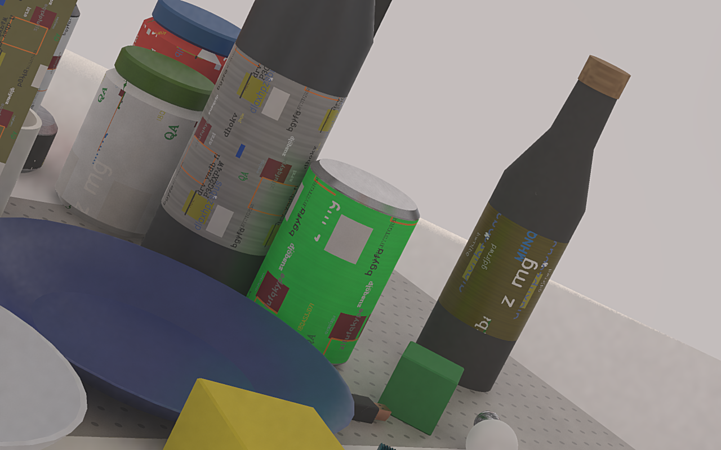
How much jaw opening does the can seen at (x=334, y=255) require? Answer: approximately 0.073 m
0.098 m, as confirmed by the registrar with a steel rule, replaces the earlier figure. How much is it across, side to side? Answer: 0.098 m
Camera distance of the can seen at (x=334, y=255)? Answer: approximately 1.382 m
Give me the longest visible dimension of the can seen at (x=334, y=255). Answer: approximately 0.148 m
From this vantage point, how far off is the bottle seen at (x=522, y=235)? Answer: approximately 1.514 m
